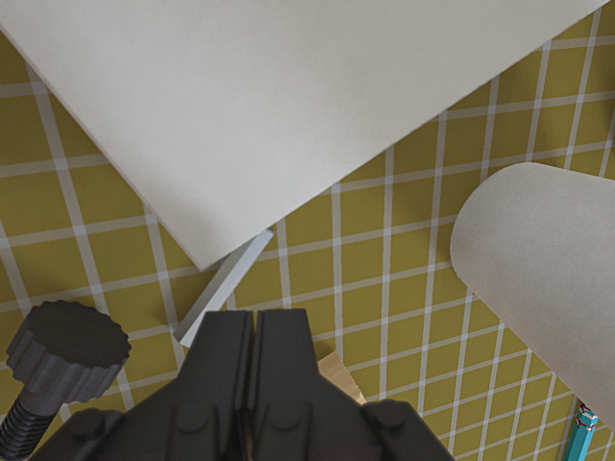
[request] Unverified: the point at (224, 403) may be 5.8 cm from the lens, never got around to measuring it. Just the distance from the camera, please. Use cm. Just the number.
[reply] 7.2
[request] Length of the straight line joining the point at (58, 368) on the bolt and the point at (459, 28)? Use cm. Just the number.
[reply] 10.8
